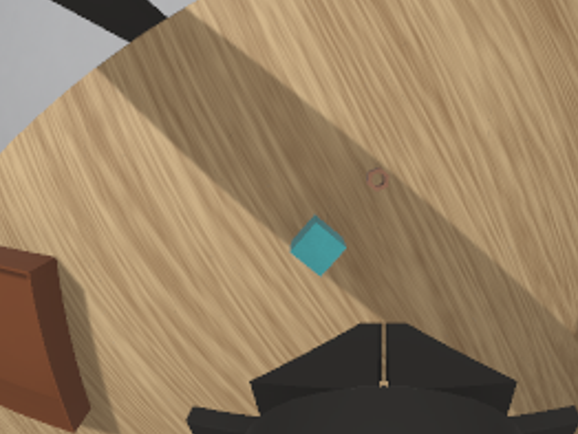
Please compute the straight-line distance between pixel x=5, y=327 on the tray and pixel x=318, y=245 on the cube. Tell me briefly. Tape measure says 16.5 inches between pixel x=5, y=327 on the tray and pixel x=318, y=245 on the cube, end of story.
16.5 inches, as you mentioned.
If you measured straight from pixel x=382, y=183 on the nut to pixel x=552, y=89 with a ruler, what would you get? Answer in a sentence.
It comes to 8.2 inches.
